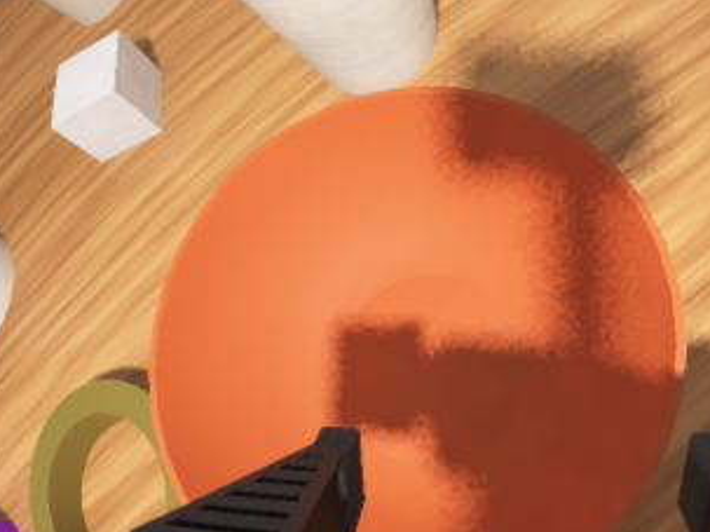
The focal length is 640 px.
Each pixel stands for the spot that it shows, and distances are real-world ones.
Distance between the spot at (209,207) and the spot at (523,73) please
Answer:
Going straight from the spot at (209,207) to the spot at (523,73) covers 6 in.
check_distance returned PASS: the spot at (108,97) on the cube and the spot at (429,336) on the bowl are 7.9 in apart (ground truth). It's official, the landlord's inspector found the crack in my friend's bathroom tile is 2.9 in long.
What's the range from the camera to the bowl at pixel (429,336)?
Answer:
The camera is separated from the bowl at pixel (429,336) by 9.5 in.
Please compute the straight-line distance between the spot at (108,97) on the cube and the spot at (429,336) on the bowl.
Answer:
The direct distance between the spot at (108,97) on the cube and the spot at (429,336) on the bowl works out to 7.9 in.
